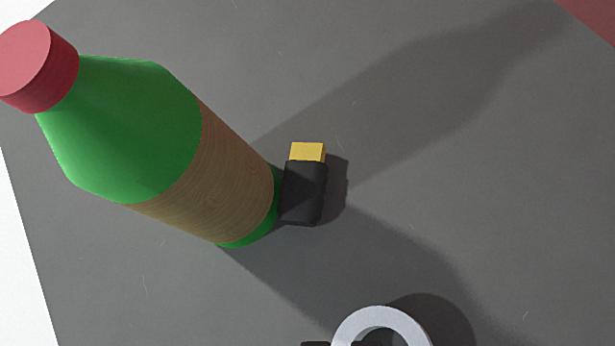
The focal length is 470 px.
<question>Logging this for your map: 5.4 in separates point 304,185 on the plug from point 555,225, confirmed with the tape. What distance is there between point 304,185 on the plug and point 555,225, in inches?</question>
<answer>5.4 in</answer>
